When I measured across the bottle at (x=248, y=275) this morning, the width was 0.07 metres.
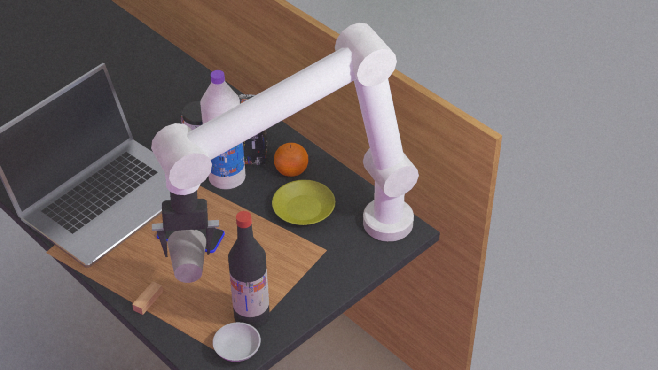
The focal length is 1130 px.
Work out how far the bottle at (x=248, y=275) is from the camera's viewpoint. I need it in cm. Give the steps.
Actual size = 7.0 cm (your figure)
Edges: (229, 271), (266, 268)
Size in pixels = √((266 − 229)² + (271 − 268)²) = 37 px
Depth = focal length × actual size / size in pixels = 1130 × 7.0 / 37 = 213.8 cm
